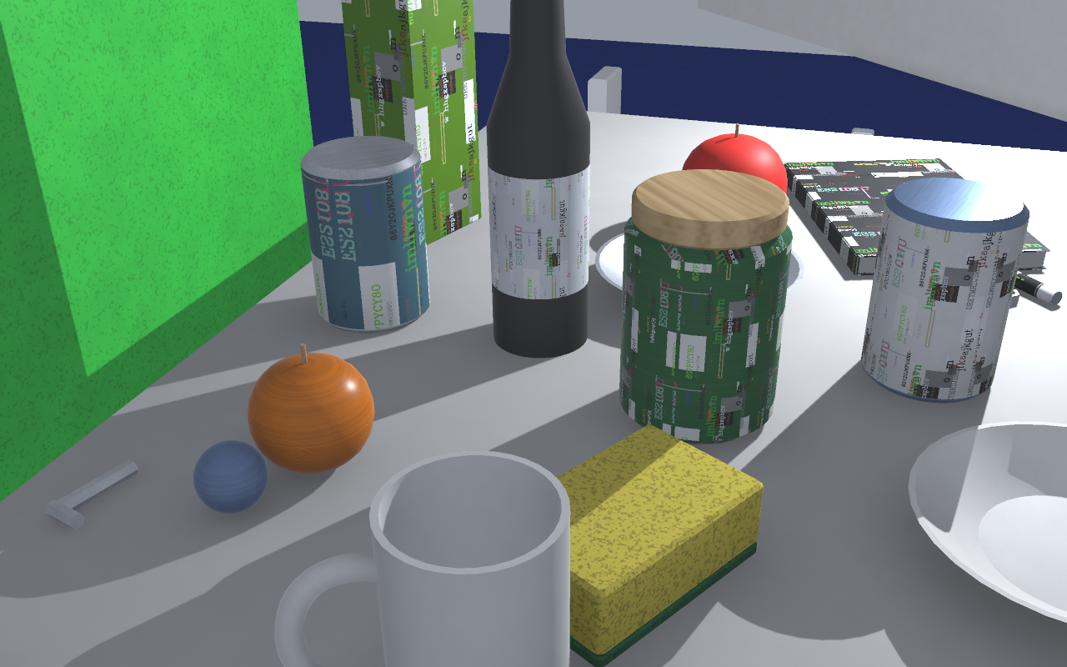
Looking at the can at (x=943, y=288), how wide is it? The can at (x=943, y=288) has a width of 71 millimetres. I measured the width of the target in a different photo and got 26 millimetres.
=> That's given as 71 millimetres.
